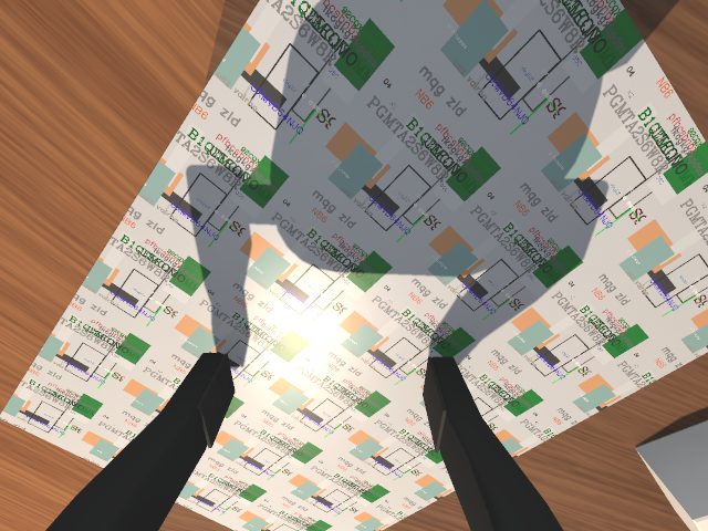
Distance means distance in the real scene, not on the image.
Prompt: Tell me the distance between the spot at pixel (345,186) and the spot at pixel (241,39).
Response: 5.2 centimeters.

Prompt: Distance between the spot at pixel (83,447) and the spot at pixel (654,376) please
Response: 28.4 centimeters.

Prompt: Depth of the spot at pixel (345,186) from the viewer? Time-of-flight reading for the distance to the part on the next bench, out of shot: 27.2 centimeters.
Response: 11.2 centimeters.

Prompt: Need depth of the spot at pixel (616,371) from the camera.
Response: 14.3 centimeters.

